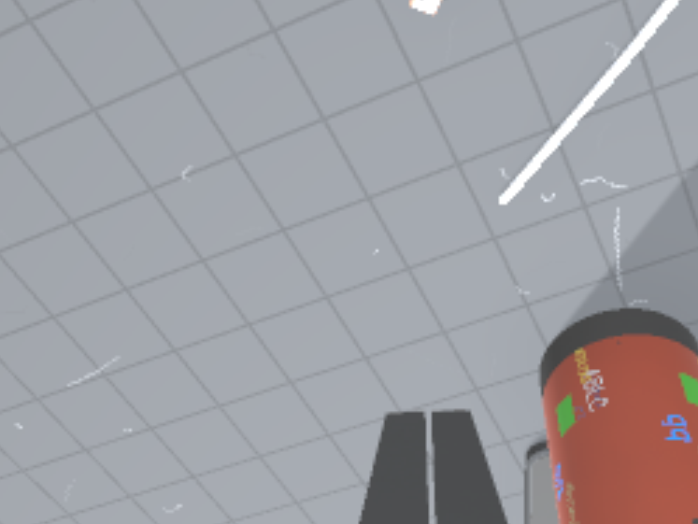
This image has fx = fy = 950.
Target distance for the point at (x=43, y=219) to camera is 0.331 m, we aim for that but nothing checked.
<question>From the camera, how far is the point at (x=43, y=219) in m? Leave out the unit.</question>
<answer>0.344</answer>
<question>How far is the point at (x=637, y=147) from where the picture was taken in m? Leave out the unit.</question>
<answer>0.31</answer>
